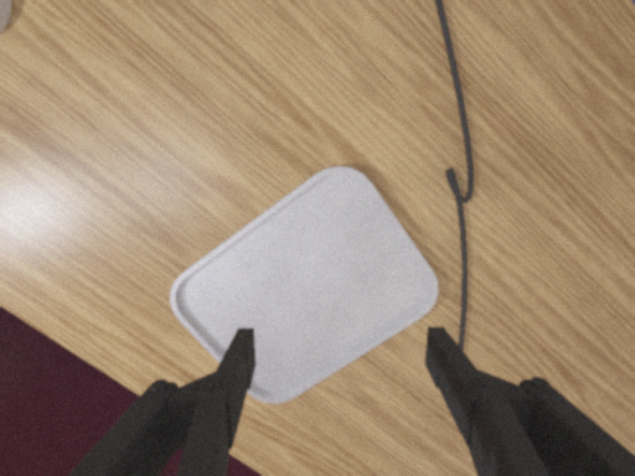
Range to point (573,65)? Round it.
13 inches.

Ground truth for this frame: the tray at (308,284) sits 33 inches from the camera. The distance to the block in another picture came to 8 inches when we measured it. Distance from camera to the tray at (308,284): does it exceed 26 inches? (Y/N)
Y.

